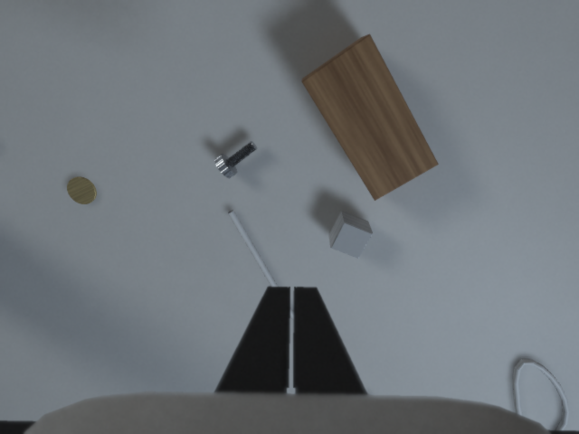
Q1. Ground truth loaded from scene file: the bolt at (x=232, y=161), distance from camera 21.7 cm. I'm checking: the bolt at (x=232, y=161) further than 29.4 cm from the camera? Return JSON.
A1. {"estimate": false}

